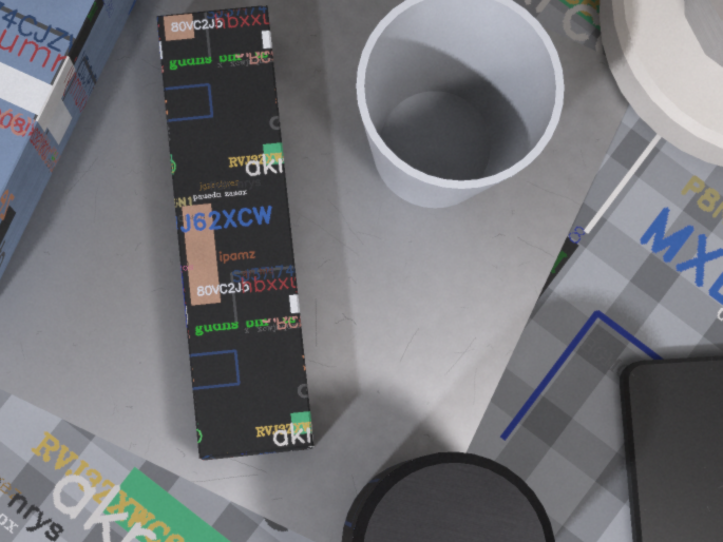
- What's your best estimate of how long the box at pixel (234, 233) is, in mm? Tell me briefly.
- About 186 mm.
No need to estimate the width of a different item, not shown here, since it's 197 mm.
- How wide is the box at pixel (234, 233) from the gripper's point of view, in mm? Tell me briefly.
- Approximately 46 mm.
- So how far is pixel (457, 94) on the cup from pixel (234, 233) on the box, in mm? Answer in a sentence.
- It's about 122 mm.
